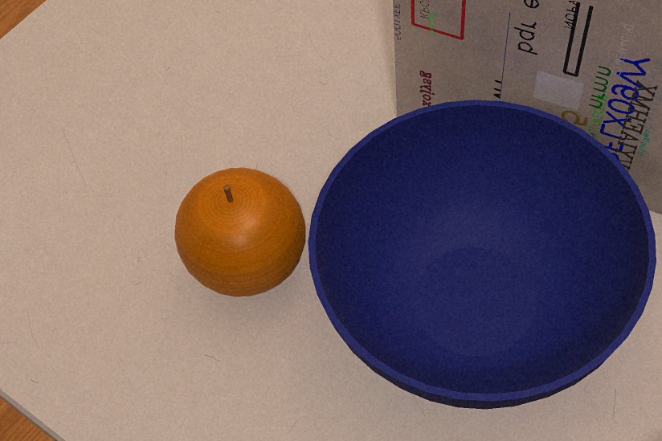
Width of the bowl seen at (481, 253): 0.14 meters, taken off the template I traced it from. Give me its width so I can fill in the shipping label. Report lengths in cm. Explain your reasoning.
Real span ≈ 14.0 cm (as stated)
There's nothing to calculate: the width is 14.0 cm.
